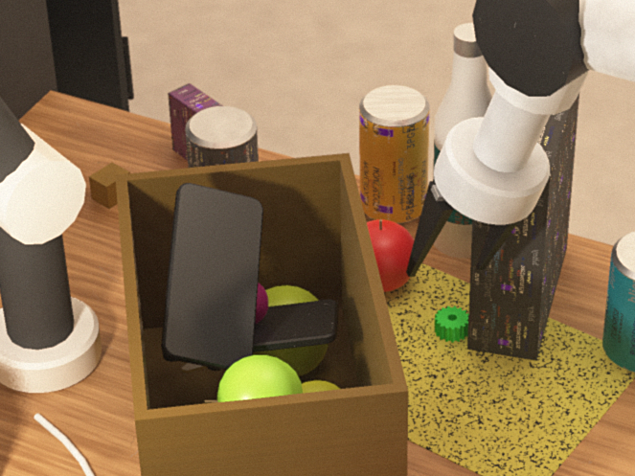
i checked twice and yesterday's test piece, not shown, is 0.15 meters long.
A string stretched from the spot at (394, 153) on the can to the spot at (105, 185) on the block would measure 0.29 meters.
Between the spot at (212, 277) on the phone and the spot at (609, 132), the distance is 2.04 meters.
